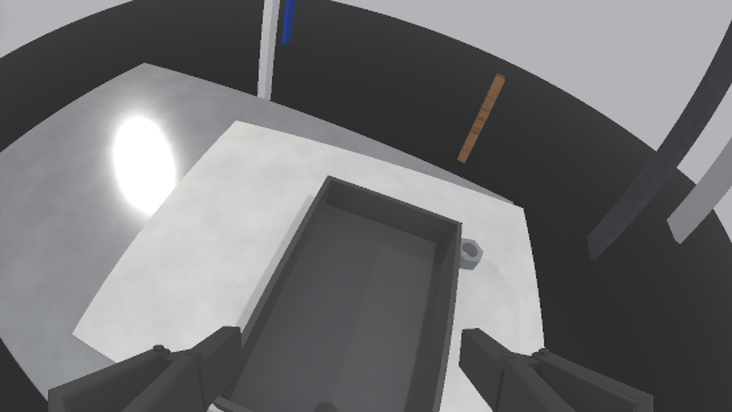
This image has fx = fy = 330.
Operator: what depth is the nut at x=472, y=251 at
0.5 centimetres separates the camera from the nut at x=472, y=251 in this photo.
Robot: I think there's been a mix-up: it looks like 37.8 centimetres, not 0.5 centimetres.
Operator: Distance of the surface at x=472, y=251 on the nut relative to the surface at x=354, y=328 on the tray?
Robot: 17.5 centimetres.
